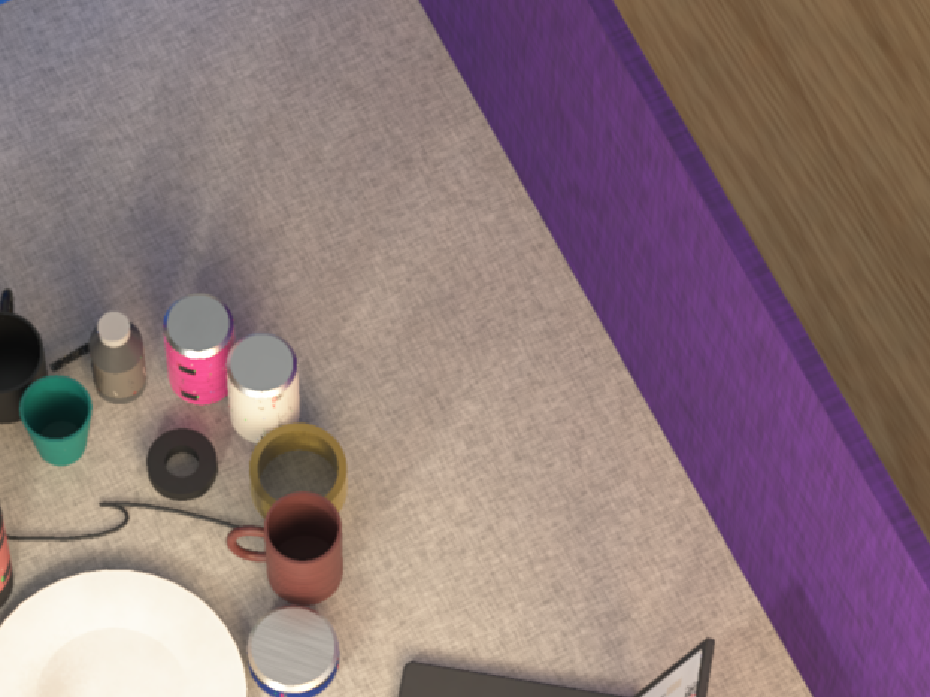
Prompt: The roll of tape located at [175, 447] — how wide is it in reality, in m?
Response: 0.07 m.

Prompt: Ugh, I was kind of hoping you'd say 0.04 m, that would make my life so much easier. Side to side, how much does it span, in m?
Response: 0.07 m.

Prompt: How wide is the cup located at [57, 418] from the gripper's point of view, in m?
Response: 0.07 m.

